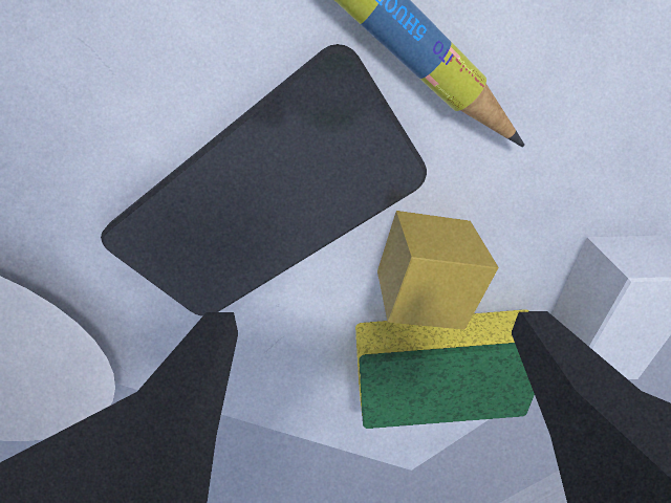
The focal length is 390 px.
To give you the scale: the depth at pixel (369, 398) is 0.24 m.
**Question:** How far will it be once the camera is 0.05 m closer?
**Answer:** 0.19 m

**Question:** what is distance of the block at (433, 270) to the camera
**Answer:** 0.171 m

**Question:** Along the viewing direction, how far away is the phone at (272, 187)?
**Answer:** 0.179 m

